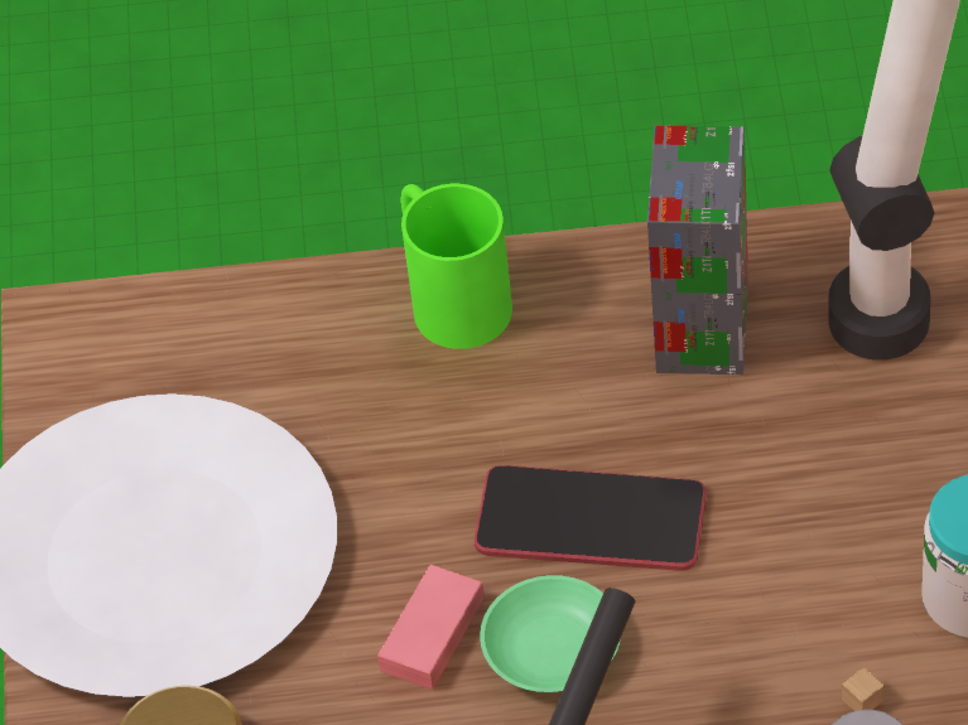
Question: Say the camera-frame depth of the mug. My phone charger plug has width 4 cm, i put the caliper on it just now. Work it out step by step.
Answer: Actual size: about 7.0 cm
Edge pixels: (408, 269), (506, 259)
Size in the image = sqrt((506 - 408)^2 + (269 - 259)^2) = 99 px
Focal length: about 3670 px
Depth = focal length * actual size / size in the image = 3670 * 7.0 / 99 = 259.5 cm
